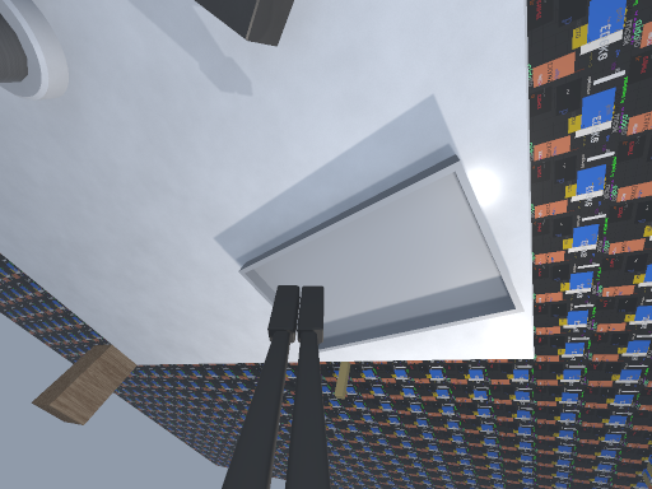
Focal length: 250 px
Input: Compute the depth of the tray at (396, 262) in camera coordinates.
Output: 26.3 cm
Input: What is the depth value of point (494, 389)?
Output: 153.9 cm
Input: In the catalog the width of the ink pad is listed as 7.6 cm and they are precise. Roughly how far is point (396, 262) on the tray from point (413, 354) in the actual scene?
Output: 16.3 cm
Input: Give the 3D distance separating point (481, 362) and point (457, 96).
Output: 167.9 cm
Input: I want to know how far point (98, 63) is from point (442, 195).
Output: 32.4 cm
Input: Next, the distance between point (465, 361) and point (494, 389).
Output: 31.7 cm
